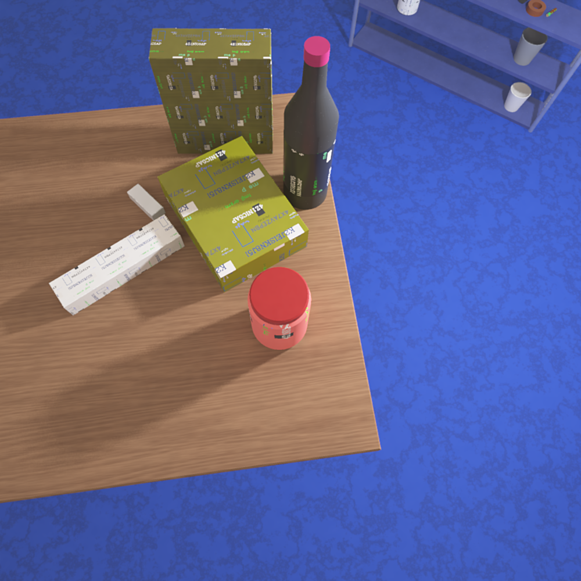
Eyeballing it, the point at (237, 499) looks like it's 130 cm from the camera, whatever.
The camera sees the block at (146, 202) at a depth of 81.5 cm.
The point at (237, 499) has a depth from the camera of 145.4 cm.
